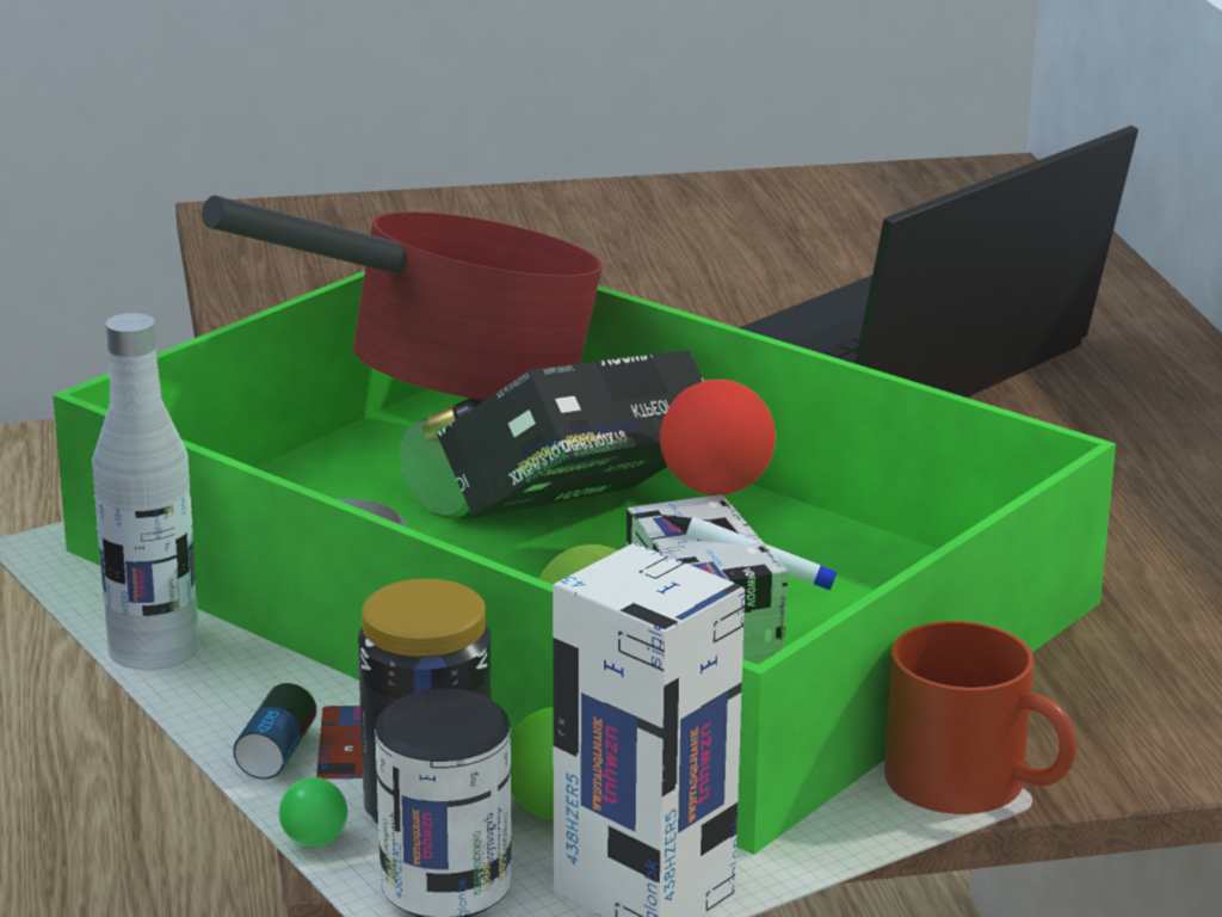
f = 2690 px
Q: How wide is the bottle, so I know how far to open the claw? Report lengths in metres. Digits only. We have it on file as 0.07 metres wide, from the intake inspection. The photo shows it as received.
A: 0.07
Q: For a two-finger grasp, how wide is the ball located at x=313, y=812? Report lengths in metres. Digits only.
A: 0.05
